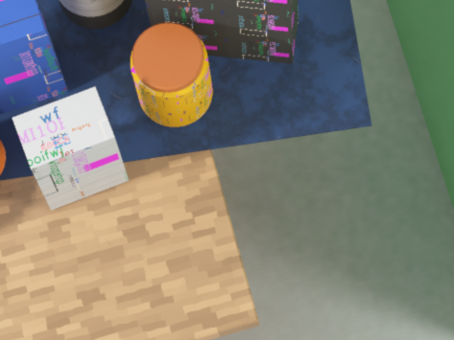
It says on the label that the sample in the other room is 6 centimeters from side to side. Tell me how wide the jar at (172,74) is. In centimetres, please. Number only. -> 8
